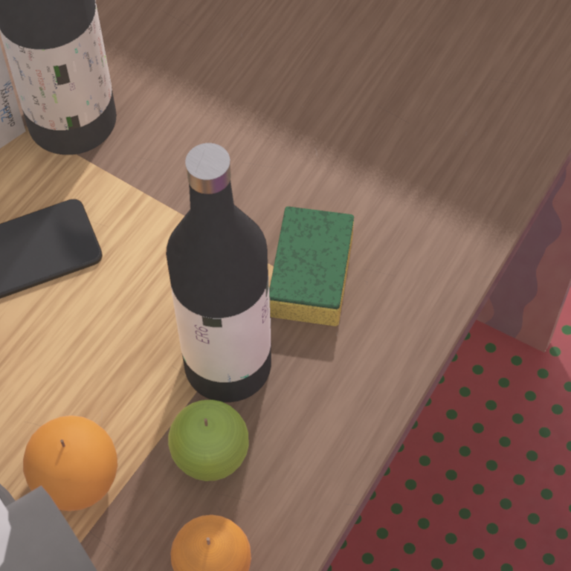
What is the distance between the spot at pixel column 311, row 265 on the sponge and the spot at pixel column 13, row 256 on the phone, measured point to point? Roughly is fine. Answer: 27 centimetres
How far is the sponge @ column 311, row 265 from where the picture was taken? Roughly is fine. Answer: 115 centimetres
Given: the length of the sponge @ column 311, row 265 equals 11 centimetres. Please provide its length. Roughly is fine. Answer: 11 centimetres
